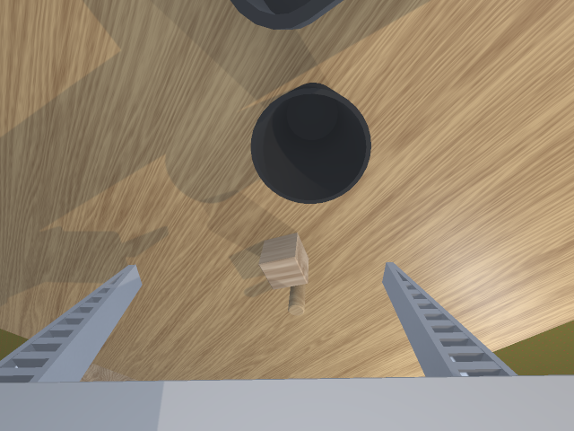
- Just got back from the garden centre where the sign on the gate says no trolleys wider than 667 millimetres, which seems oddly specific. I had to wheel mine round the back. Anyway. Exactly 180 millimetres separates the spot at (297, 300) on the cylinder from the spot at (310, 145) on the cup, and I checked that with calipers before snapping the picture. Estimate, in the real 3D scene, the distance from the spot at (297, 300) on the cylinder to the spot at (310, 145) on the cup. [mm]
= 180
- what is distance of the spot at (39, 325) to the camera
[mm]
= 521
